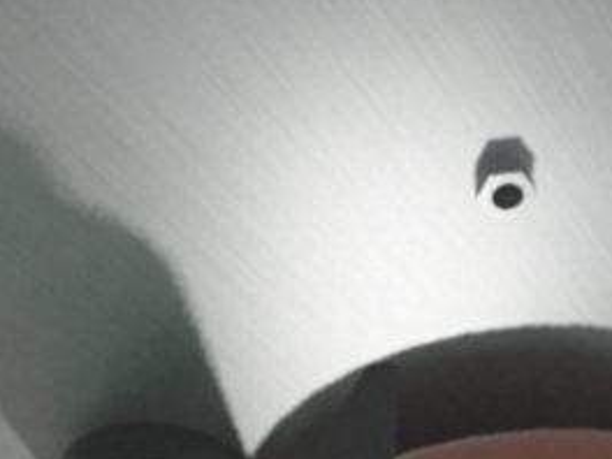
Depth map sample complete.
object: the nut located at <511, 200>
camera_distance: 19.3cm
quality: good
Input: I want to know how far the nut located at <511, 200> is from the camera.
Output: 19.3cm
